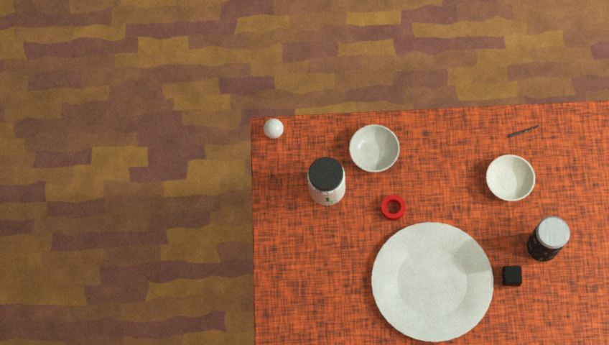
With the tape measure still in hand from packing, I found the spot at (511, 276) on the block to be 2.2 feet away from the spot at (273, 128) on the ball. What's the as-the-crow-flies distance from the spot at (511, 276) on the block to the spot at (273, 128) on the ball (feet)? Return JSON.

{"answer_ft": 2.2}

